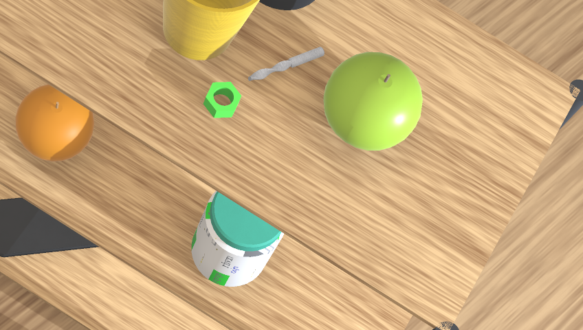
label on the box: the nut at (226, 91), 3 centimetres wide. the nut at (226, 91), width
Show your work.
Physical size ≈ 3.0 cm (your figure)
So the width is 3.0 cm.
